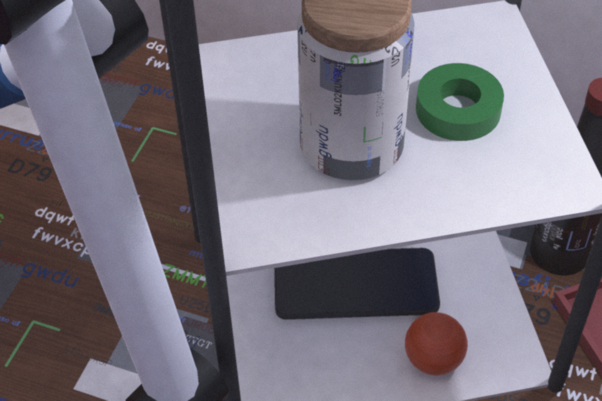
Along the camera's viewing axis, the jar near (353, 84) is 28.5 inches out.
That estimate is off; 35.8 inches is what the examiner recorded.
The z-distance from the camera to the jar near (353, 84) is 35.8 inches.
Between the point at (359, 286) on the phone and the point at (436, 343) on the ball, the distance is 6.1 inches.
